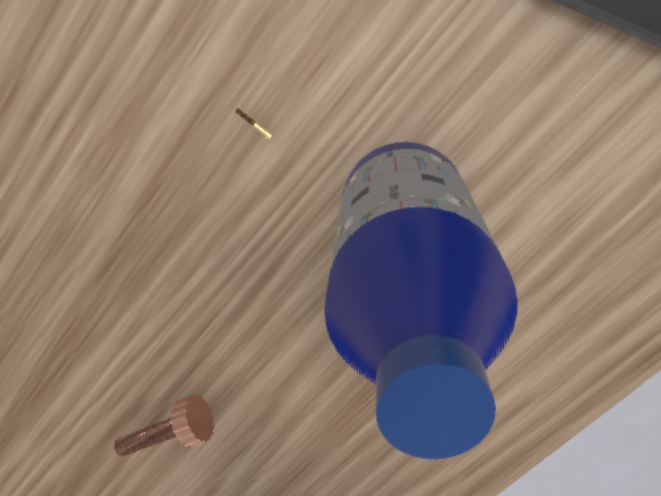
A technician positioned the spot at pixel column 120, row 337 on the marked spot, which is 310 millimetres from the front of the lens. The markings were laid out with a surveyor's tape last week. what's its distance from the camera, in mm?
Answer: 310 millimetres
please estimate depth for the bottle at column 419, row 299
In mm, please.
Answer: 144 millimetres
